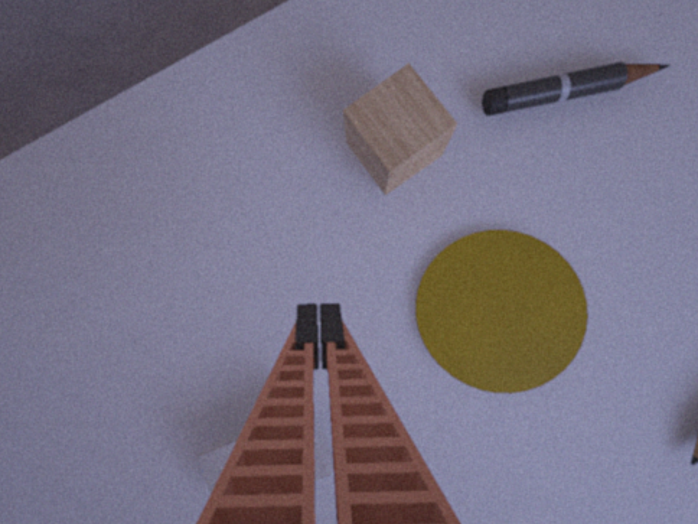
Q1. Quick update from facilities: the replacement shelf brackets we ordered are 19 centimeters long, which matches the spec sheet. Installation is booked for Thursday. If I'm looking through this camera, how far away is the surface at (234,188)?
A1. ~27.7 centimeters.

